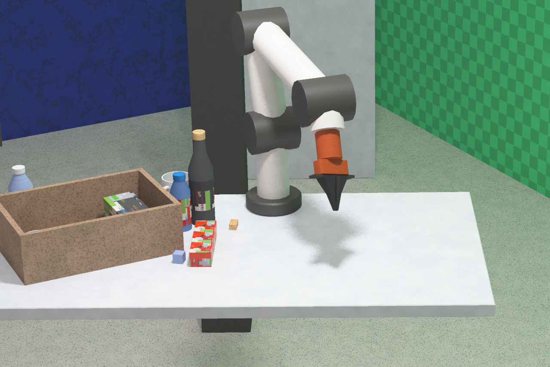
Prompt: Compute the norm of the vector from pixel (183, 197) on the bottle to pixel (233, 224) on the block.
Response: 0.5 feet

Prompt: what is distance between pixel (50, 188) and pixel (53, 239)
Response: 0.8 feet

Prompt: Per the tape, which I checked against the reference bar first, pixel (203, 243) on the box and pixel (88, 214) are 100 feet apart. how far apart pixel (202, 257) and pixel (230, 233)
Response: 0.6 feet

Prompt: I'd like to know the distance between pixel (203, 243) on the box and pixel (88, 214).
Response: Roughly 1.1 feet. The 100 feet figure must have the wrong number or unit.

